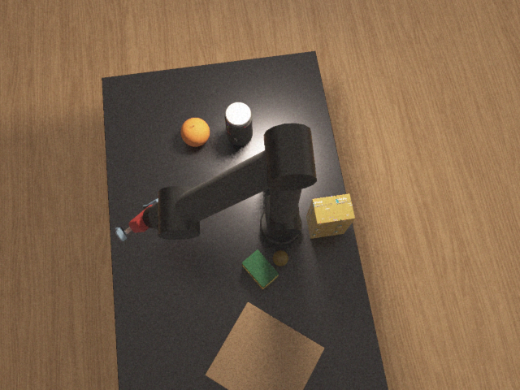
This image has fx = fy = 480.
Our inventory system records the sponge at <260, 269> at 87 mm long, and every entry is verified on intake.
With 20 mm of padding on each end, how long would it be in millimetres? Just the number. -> 127
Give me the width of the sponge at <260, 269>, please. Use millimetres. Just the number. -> 59
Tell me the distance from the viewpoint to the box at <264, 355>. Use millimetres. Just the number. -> 1174
